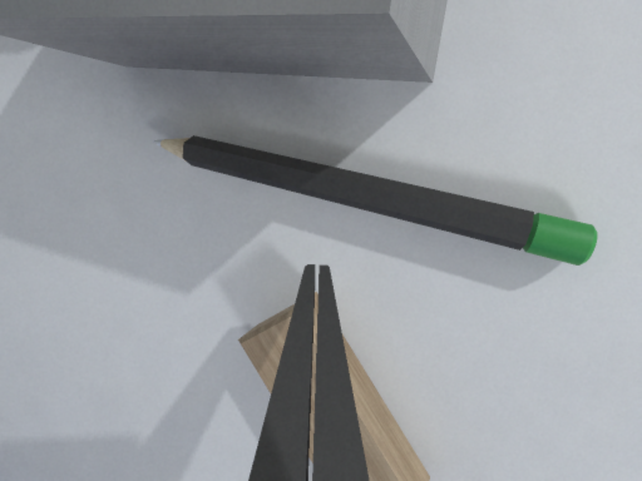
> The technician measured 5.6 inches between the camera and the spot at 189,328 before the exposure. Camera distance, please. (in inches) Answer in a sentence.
The distance between the lens and the spot at 189,328 is 5.6 inches.
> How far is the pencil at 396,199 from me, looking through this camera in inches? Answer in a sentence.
The camera is separated from the pencil at 396,199 by 3.6 inches.
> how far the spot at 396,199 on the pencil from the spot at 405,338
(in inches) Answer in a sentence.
The 3D distance between the spot at 396,199 on the pencil and the spot at 405,338 comes to 1.7 inches.
